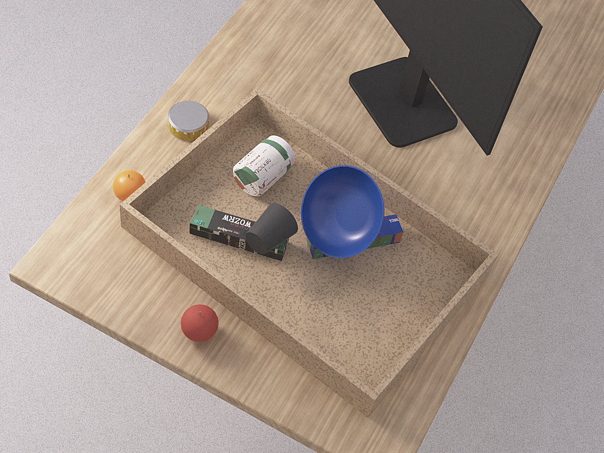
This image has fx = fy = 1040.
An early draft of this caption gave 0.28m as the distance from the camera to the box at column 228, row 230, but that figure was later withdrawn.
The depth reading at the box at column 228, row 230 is 1.98m.
